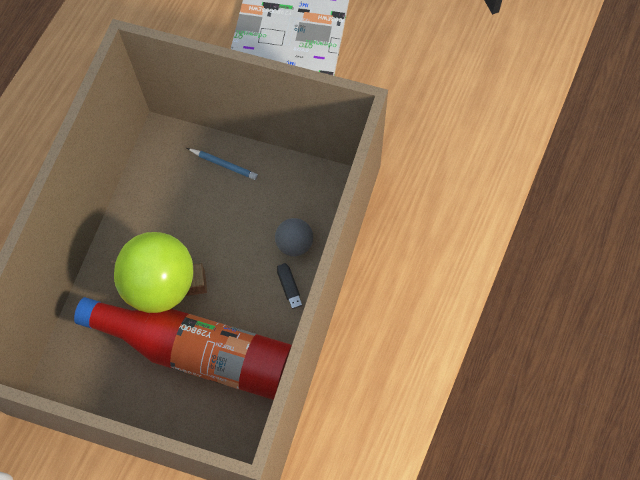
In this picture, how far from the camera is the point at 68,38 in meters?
1.115
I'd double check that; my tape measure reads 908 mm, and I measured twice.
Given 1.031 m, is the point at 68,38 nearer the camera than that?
Yes.
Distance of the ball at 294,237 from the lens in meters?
0.781
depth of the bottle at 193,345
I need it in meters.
0.729
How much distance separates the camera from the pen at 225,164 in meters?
0.84
